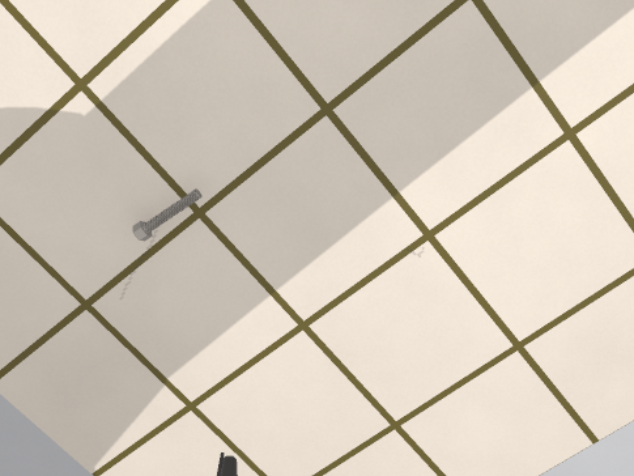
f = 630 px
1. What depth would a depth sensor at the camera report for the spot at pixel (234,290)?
7.2 inches
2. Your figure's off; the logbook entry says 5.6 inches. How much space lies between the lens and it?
5.6 inches
